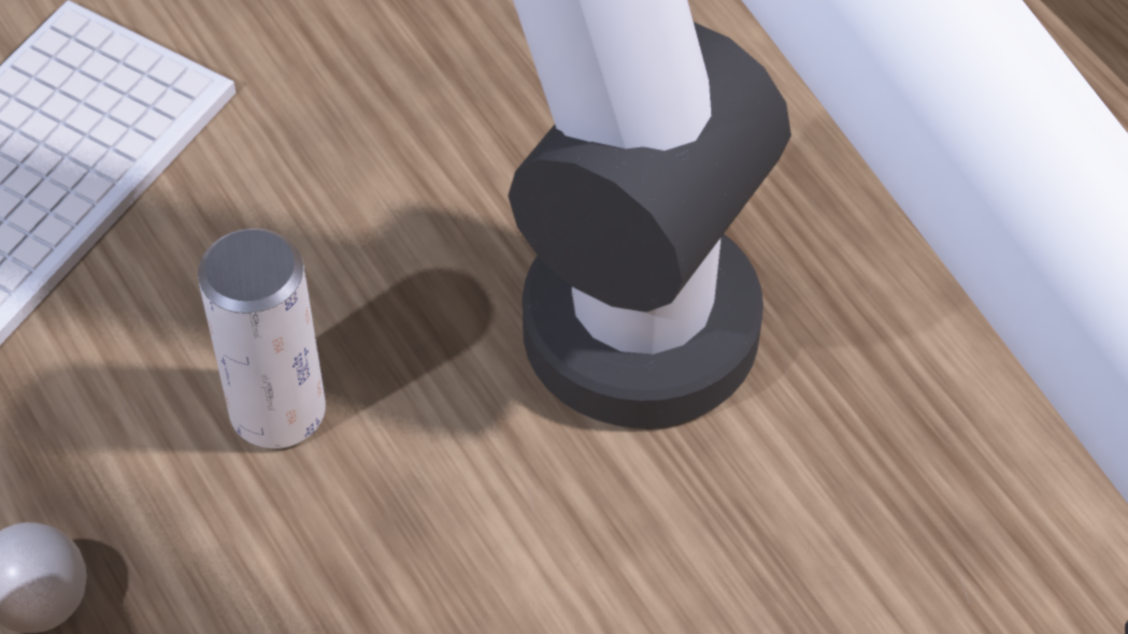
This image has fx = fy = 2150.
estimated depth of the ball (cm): 107.3
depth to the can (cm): 108.2
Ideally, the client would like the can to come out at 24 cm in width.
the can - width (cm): 5.2
